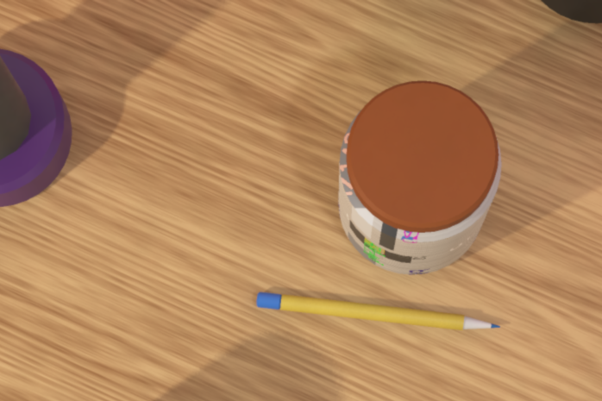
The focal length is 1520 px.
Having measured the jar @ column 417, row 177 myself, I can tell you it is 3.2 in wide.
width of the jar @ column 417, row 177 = 3.2 in.
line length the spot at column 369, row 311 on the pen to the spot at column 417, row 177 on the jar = 4.4 in.
